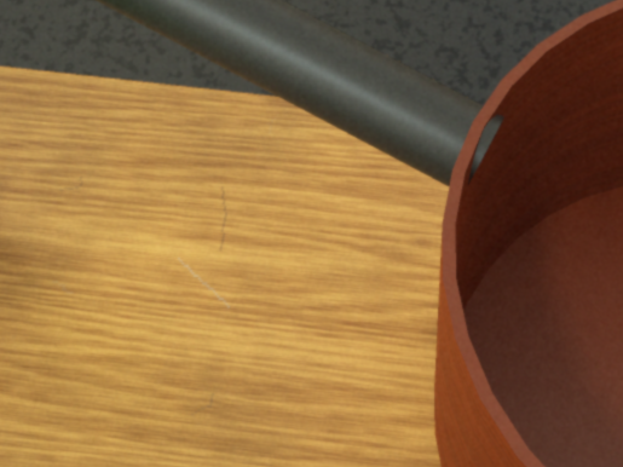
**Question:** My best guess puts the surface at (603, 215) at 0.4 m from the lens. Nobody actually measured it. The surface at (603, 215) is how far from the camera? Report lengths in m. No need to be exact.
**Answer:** 0.38

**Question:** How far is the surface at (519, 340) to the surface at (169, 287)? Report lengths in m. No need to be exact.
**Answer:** 0.11

